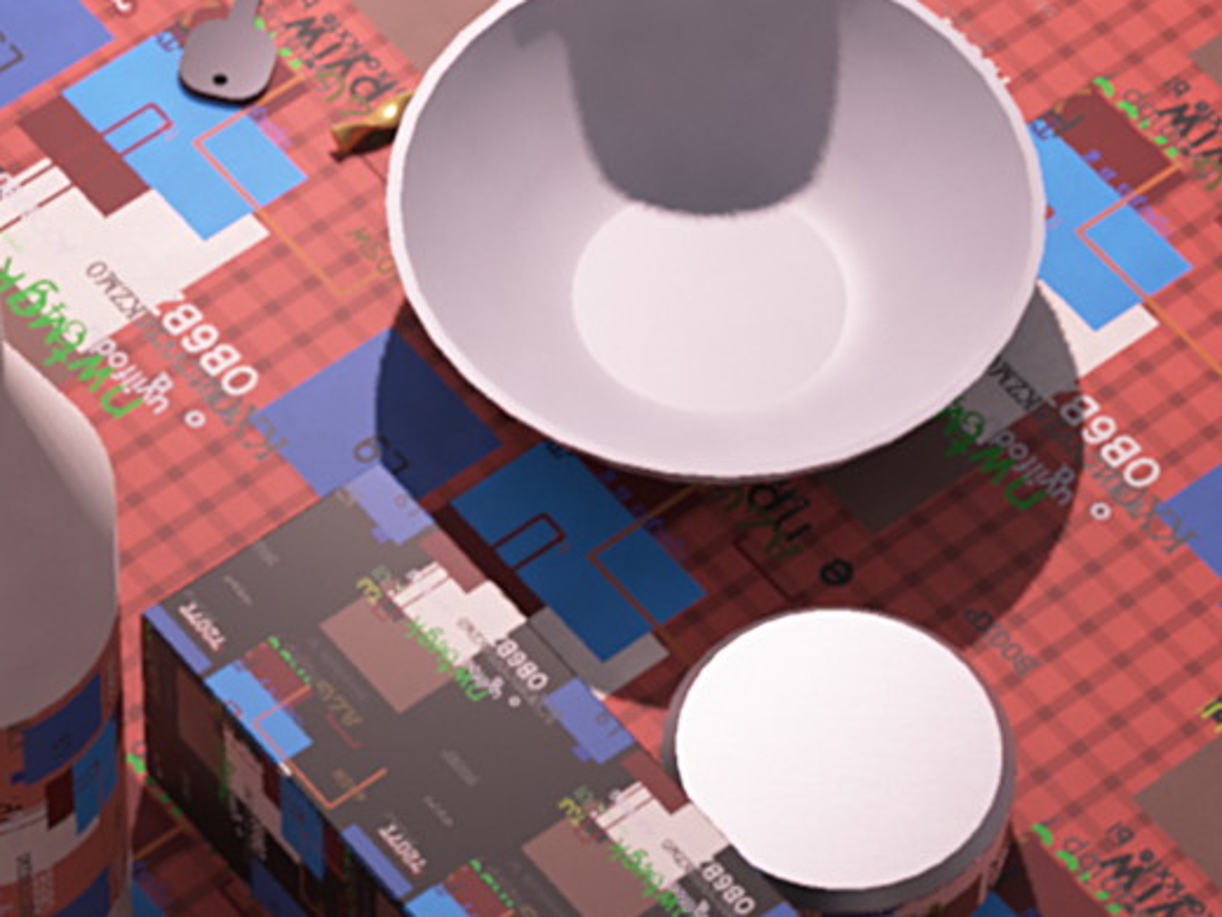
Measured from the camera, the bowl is 6.5 feet away.
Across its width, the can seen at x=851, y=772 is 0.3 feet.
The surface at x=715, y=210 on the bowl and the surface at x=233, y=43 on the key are 0.5 feet apart.
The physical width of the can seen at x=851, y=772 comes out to 0.3 feet.
